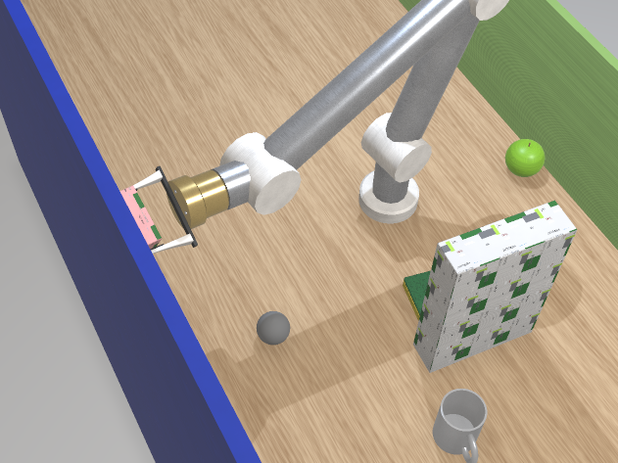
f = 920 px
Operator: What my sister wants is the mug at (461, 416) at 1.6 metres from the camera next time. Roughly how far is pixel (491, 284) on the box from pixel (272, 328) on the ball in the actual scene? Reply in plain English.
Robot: 0.37 metres or so.
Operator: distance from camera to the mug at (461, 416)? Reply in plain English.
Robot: Approximately 1.48 metres.
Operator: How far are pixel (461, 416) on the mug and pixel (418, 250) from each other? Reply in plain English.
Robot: 0.33 metres
